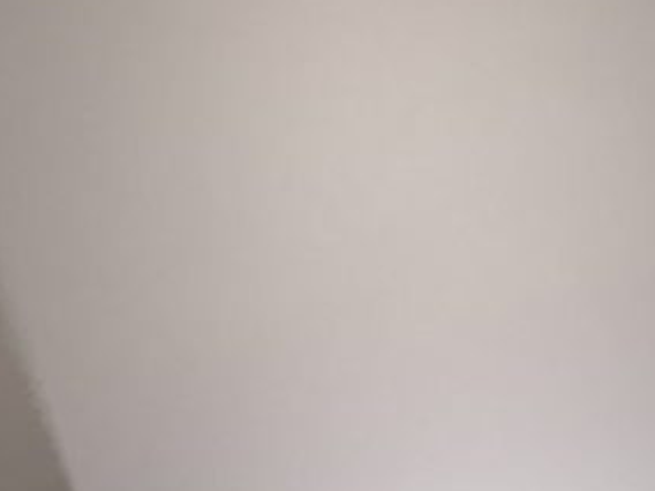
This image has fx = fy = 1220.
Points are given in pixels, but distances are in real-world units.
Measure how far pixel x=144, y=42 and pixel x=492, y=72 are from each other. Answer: Around 2.5 cm.
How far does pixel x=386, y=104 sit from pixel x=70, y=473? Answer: Estimated: 3.9 cm.
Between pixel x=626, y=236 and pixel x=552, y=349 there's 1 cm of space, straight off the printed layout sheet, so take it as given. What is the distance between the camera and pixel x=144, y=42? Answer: That's 8.6 cm.
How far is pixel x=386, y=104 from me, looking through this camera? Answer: 8.6 cm.
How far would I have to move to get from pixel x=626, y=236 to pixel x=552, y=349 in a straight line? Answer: The answer is 1 cm.
